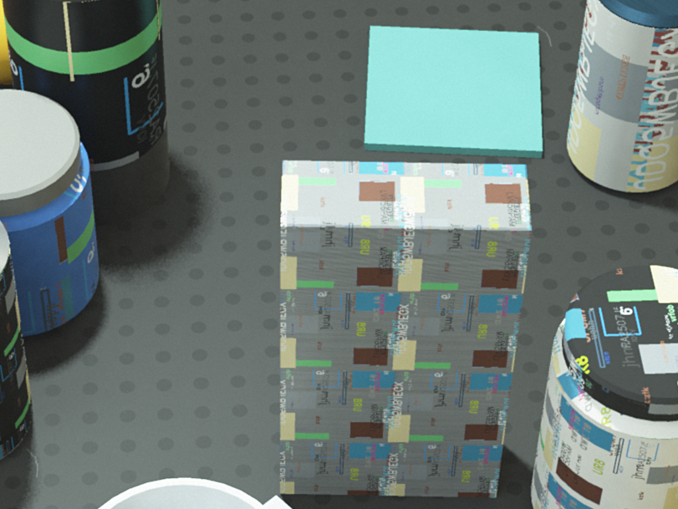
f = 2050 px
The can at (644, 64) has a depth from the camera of 100.5cm.
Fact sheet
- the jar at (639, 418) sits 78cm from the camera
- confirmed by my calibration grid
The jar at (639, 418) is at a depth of 78cm.
